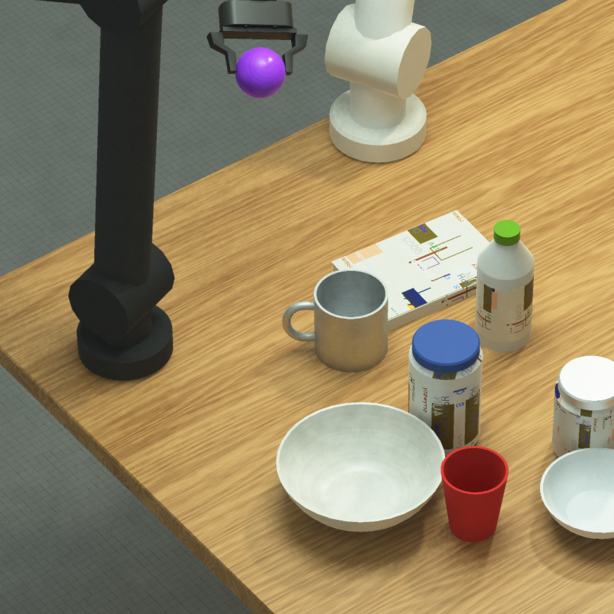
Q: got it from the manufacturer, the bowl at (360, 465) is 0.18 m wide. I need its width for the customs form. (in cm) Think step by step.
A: Actual size: about 18.0 cm (given)
So the width is 18.0 cm.
